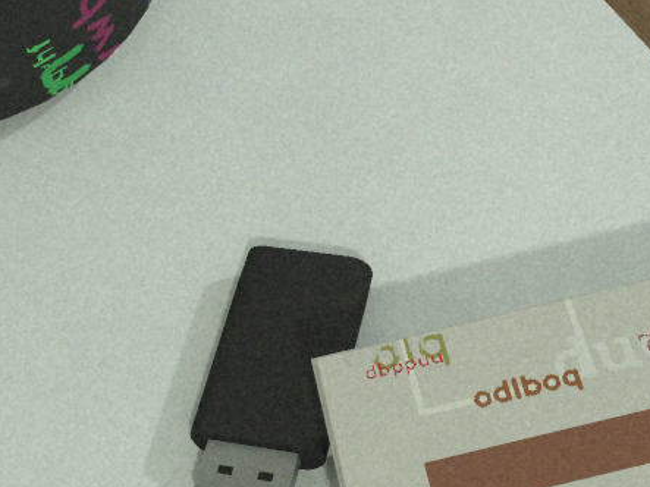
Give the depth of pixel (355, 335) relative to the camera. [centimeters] about 24.1 centimeters
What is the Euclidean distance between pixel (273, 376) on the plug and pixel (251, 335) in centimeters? about 0.8 centimeters
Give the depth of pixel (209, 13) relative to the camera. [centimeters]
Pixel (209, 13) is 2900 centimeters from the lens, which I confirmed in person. I think there's been a mix-up: it looks like 29.1 centimeters, not 2900 centimeters.
